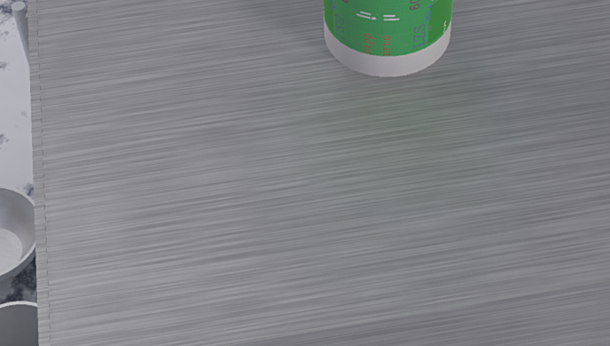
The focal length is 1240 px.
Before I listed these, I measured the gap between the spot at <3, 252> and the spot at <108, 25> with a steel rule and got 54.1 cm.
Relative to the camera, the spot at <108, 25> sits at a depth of 63.6 cm.
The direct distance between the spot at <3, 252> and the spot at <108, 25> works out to 54.1 cm.
